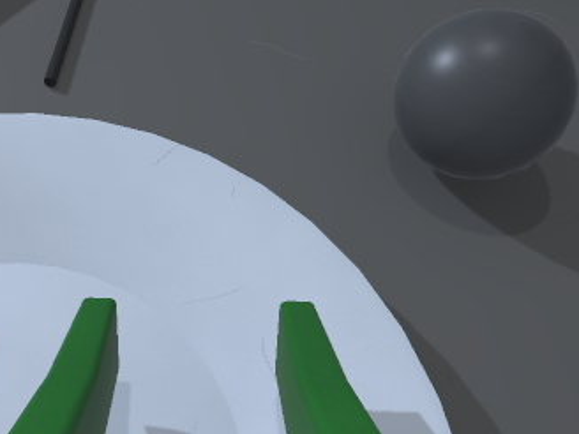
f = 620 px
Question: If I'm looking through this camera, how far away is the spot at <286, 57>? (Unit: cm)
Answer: 26.5 centimetres.

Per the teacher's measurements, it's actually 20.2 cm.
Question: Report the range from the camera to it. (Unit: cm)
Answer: 20.2 centimetres.

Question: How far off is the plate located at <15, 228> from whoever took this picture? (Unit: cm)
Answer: 13.6 centimetres.

